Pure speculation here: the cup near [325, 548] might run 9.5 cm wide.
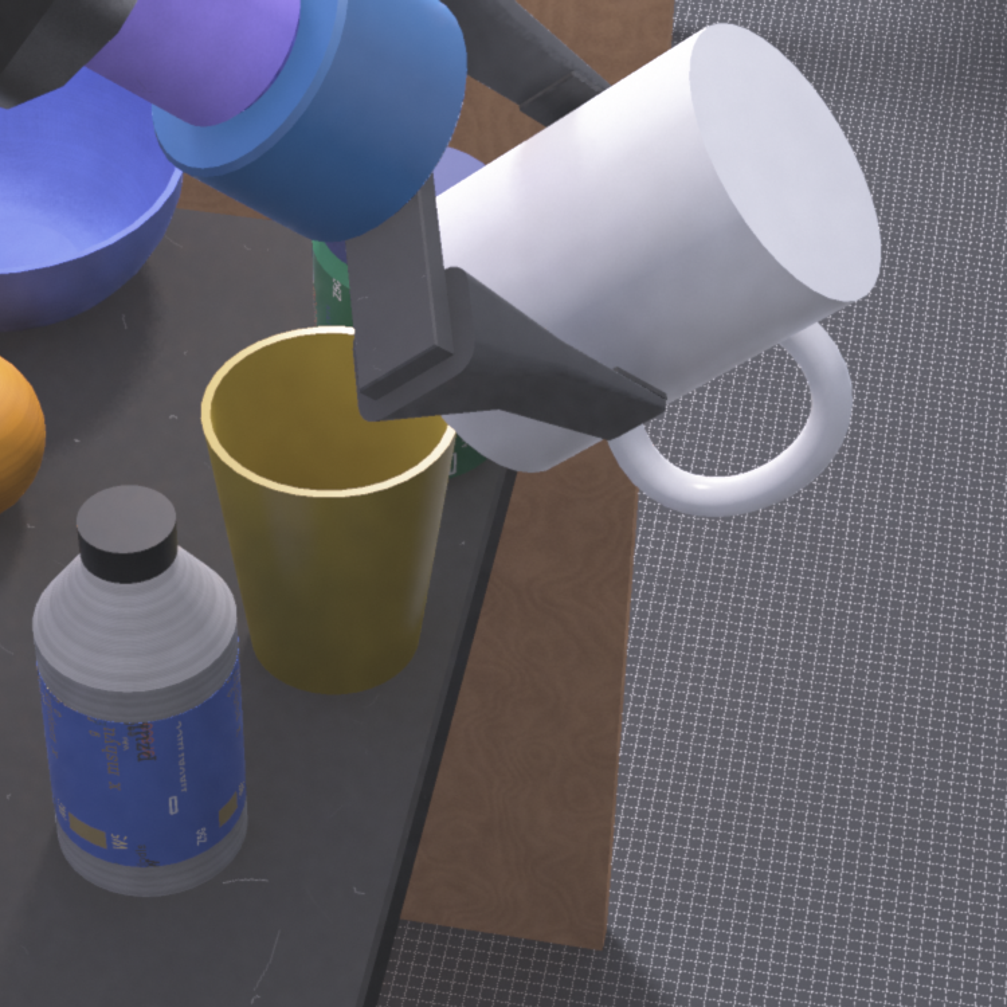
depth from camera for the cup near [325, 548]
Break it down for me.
Real span: about 7.6 cm
Edge pixels: (227, 533), (445, 484)
Span in pixels = sqrt((445 - 227)^2 + (533 - 484)^2) = 223 px
Focal length: about 3020 px
Depth = focal length * real span / span in pixels = 3020 * 7.6 / 223 = 102.9 cm
